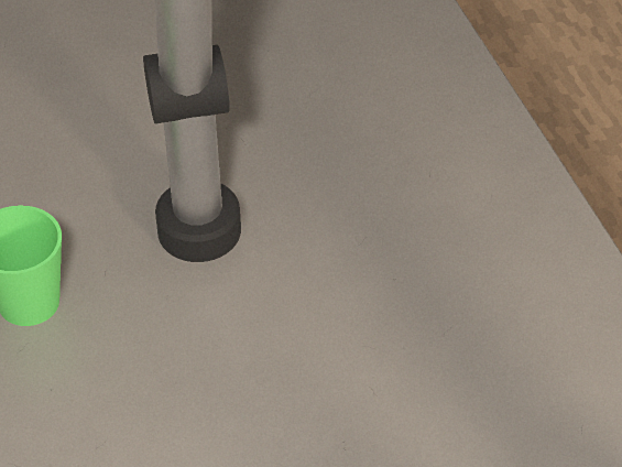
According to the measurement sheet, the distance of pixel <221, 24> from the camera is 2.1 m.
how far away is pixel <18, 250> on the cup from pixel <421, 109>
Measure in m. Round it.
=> It comes to 0.5 m.
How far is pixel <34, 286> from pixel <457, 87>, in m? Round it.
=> It comes to 0.5 m.
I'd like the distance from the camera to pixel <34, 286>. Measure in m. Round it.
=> 1.8 m from the camera.
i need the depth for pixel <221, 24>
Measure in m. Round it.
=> The answer is 2.1 m.
